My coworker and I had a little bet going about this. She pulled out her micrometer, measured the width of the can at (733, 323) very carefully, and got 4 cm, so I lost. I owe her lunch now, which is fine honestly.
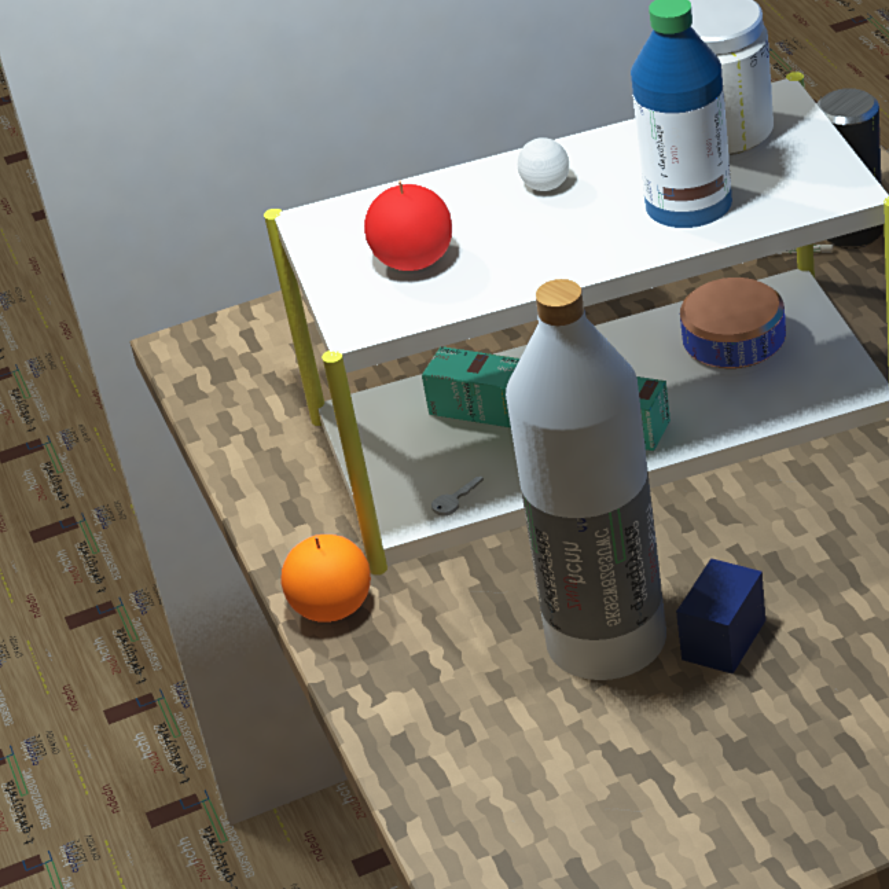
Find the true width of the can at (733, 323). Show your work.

True span ≈ 4.0 cm, as given
No estimate is needed, so the answer is 4.0 cm.
